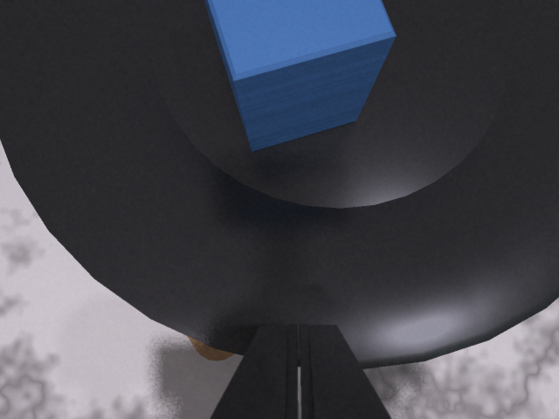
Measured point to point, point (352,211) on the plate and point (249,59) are 7 centimetres apart.
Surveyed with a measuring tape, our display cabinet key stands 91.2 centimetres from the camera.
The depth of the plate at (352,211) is 13.7 centimetres.
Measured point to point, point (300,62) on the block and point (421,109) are 7.6 centimetres apart.
